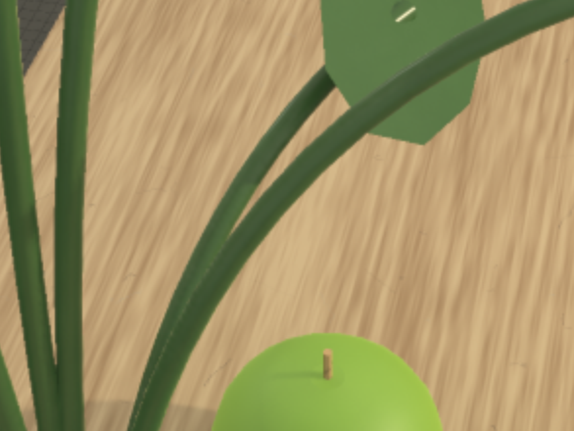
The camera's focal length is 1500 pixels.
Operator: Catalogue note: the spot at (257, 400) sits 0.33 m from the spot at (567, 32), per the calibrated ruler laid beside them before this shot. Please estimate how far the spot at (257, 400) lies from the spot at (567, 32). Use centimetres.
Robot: 33
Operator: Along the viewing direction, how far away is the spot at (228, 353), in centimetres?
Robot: 58
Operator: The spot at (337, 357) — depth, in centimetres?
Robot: 48.2
